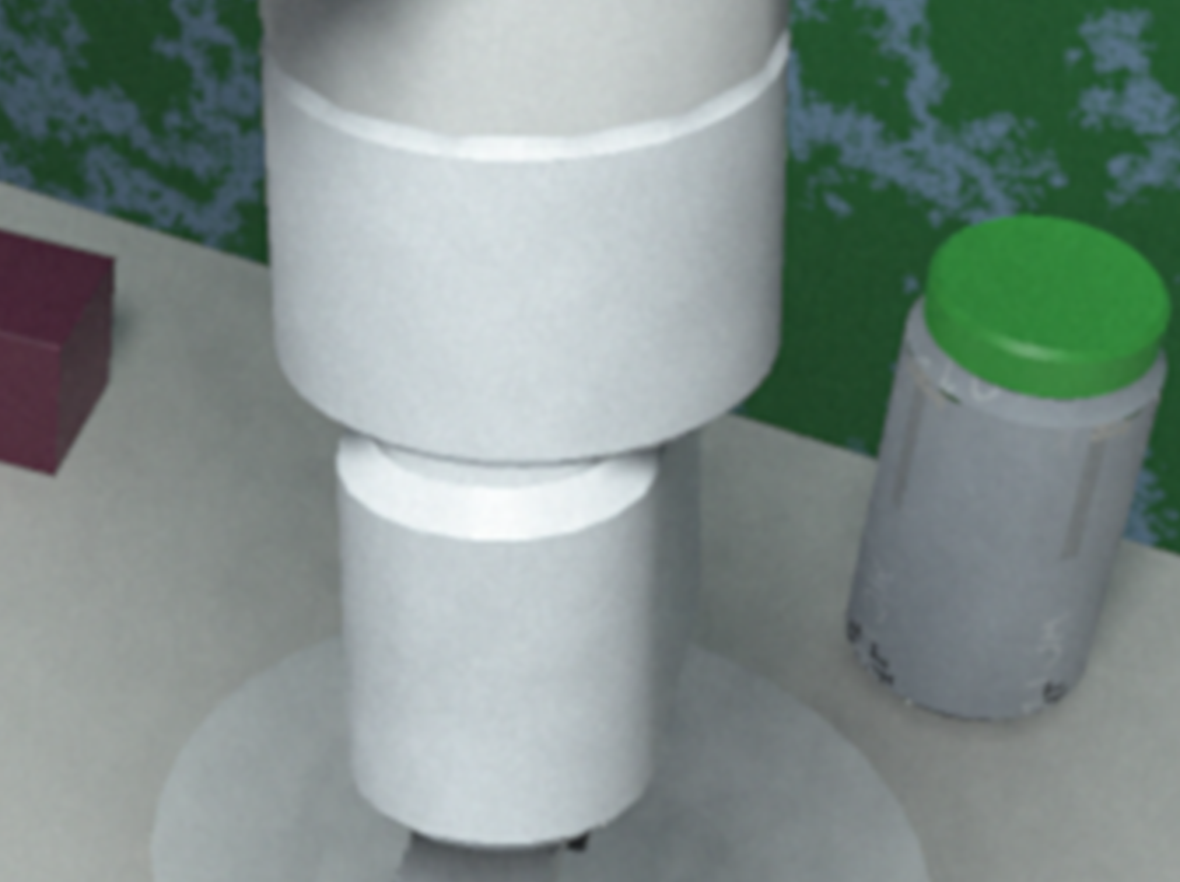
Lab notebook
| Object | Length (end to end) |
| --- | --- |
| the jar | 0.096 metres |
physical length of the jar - 0.096 metres.
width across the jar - 0.046 metres.
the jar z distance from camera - 0.747 metres.
